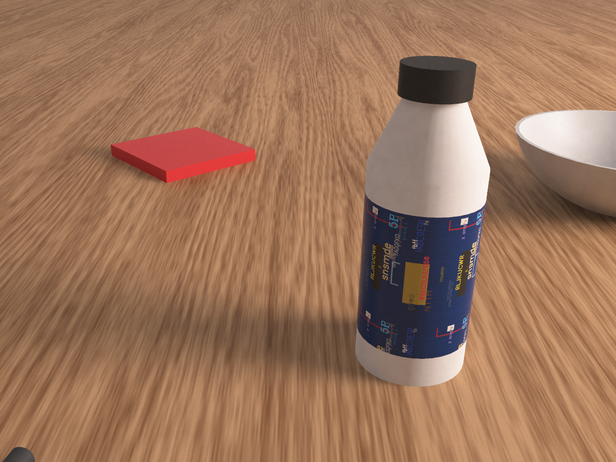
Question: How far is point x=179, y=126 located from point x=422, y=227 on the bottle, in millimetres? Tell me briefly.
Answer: Around 447 mm.

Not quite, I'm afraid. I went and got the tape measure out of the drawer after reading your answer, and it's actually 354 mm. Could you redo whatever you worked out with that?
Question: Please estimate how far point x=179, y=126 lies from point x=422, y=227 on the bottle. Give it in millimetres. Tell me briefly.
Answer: 354 mm

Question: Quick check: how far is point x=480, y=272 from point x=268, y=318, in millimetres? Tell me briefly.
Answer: Straight line: 107 mm.

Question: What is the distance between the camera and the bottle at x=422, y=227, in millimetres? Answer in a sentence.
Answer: The depth is 215 mm.

